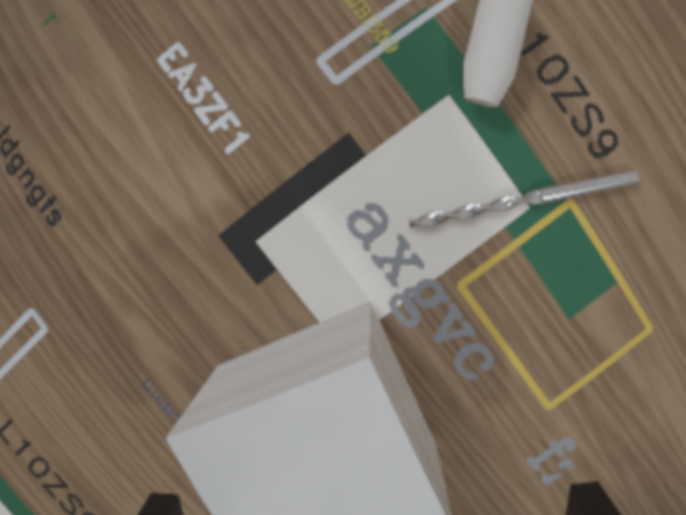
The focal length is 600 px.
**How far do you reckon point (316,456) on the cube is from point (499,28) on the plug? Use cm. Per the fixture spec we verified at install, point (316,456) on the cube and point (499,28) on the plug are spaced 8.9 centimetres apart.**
8.9 centimeters

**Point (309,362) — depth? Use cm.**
Approx. 10.7 centimeters

